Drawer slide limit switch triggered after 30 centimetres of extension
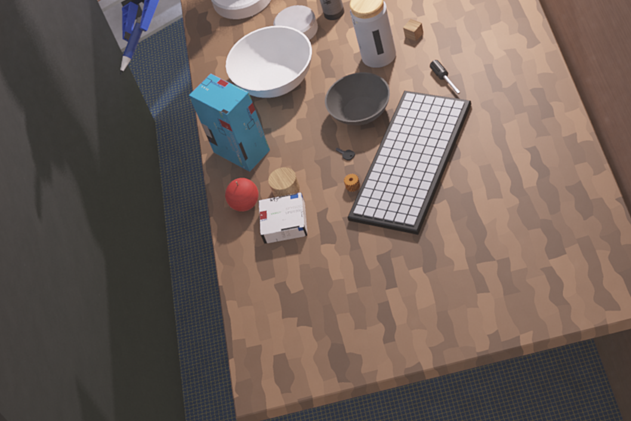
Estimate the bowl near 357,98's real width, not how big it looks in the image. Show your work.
Depth ≈ 221.4 cm
Edges: (325, 98), (388, 98)
Size in pixels = 388 - 325 = 63 px
Focal length ≈ 1190 px
Actual size = depth · size in pixels / focal length = 221.4 · 63 / 1190 = 11.7 cm
